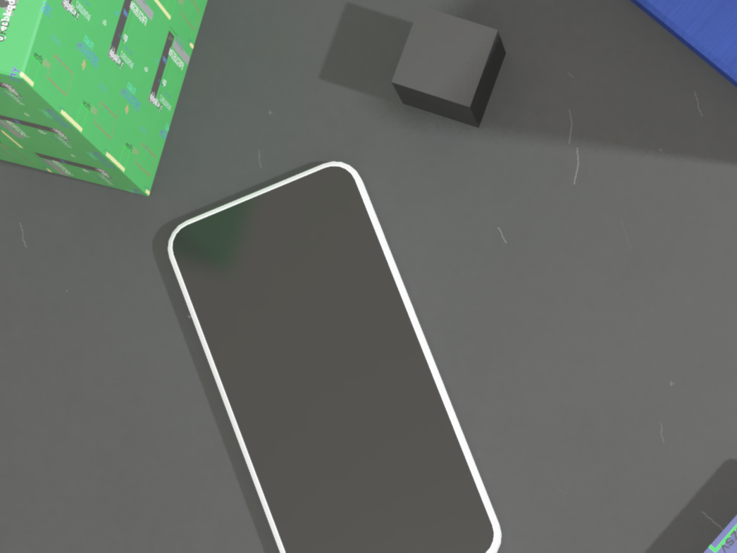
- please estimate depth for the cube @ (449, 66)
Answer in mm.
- 911 mm
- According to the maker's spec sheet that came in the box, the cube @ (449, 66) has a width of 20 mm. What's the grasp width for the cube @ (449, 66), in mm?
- 20 mm
